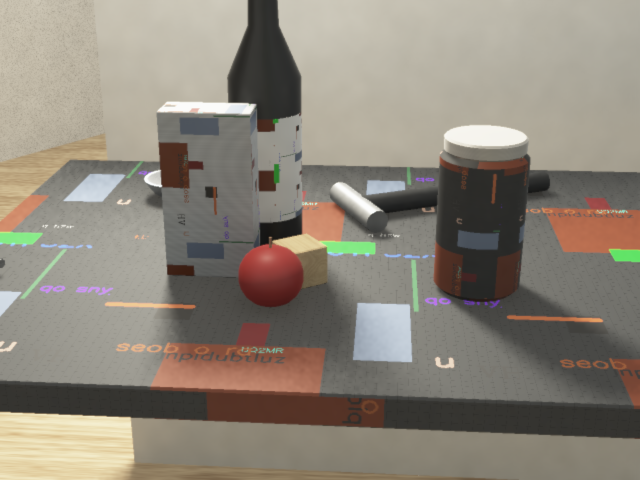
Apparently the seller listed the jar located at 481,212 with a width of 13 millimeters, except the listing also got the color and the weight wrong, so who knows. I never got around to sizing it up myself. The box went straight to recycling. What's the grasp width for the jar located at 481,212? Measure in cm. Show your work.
Depth ≈ 85.6 cm
Opposite edges: (437, 209), (525, 217)
Apparent size = sqrt((525 - 437)^2 + (217 - 209)^2) = 88 px
Focal length ≈ 920 px
Physical size = depth * apparent size / focal length = 85.6 * 88 / 920 = 8.2 cm
